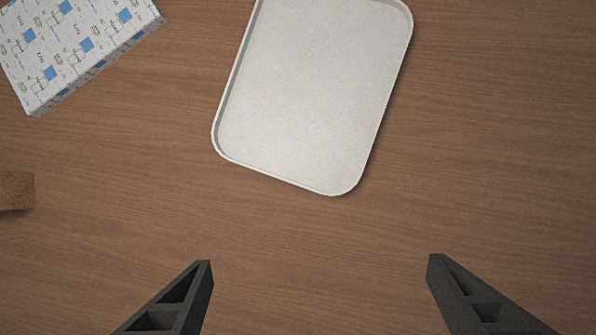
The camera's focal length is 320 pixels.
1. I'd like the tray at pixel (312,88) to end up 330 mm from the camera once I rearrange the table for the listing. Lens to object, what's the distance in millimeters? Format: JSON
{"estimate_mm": 372}
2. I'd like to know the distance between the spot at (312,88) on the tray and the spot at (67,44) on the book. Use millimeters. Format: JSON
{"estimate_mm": 325}
